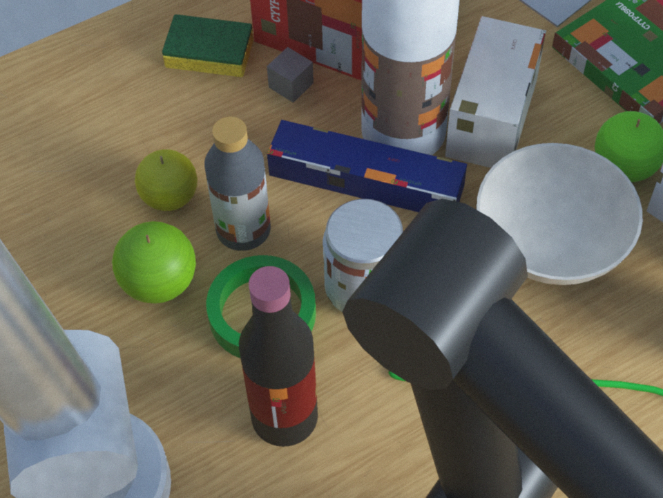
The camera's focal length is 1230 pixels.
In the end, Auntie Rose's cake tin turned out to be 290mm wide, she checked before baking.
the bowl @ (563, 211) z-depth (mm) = 1212
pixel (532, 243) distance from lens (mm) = 1193
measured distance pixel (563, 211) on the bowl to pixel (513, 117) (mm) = 109
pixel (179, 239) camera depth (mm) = 1134
